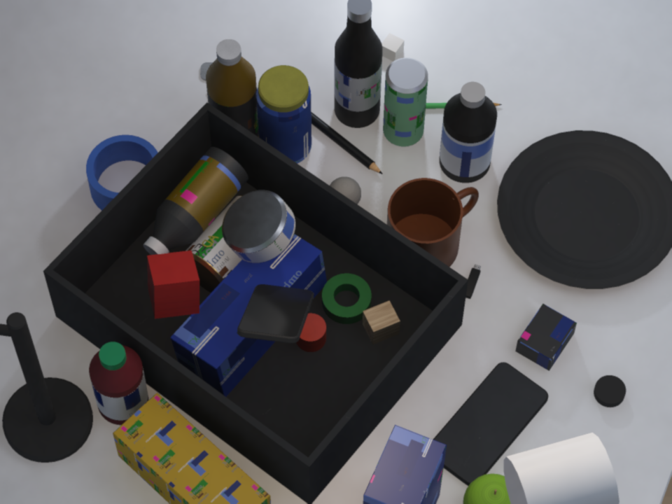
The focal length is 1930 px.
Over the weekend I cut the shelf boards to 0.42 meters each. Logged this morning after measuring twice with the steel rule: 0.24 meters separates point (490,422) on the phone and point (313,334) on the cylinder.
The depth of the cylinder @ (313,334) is 2.35 meters.
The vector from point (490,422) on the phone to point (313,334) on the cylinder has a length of 0.24 meters.
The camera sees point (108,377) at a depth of 2.24 meters.
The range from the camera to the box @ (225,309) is 2.32 meters.
